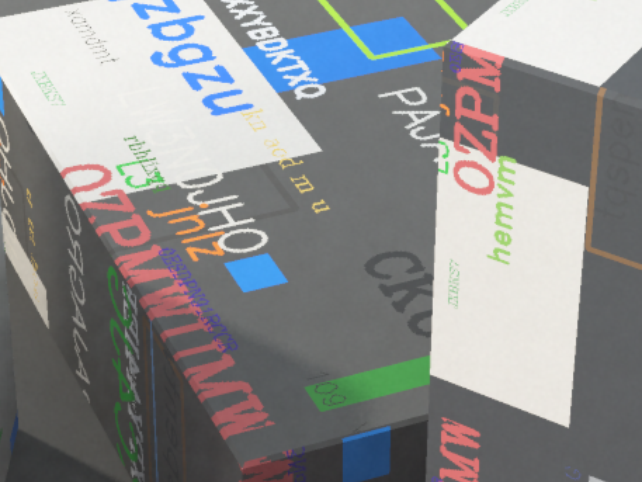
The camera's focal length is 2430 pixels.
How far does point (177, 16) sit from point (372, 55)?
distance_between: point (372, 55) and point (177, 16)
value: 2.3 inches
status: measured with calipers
2.3 inches
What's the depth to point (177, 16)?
26.8 inches
